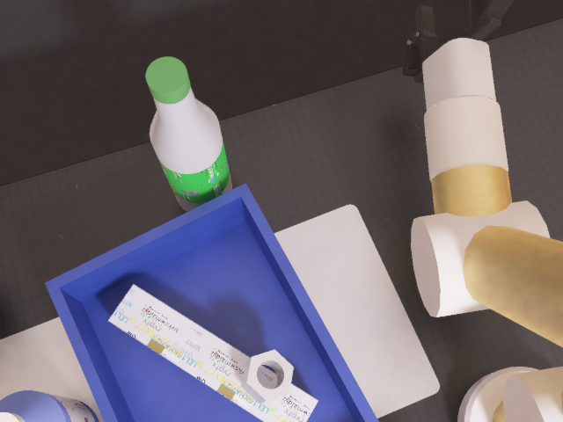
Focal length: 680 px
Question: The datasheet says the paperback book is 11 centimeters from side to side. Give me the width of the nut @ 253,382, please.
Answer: Roughly 4.8 centimeters.

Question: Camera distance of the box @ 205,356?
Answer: Roughly 61 centimeters.

